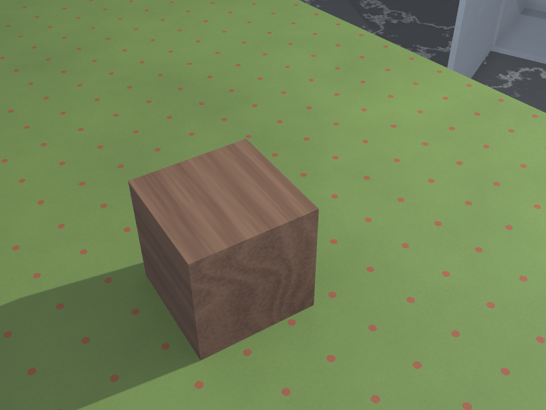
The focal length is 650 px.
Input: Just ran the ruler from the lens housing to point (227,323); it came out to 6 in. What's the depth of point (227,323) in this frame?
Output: 6 in
